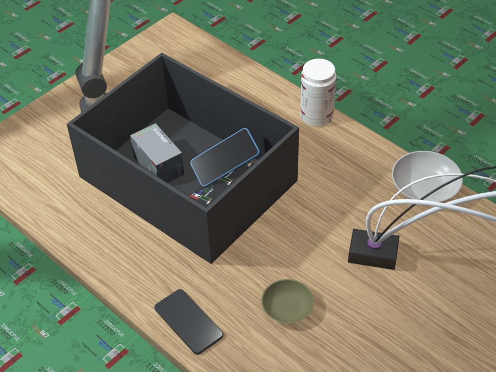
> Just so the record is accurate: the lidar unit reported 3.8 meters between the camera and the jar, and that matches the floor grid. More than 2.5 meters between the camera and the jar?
Yes
